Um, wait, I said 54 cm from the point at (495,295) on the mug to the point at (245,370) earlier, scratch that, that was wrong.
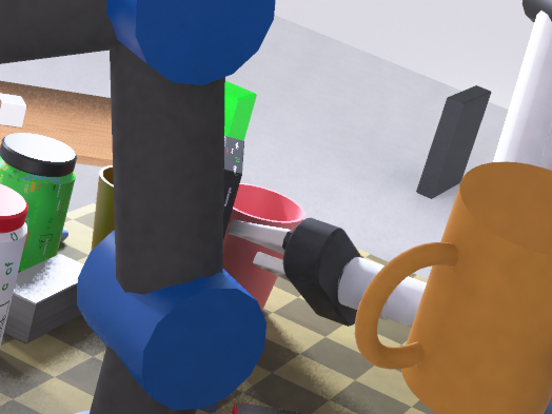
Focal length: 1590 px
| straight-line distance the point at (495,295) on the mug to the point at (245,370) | 46.5 cm |
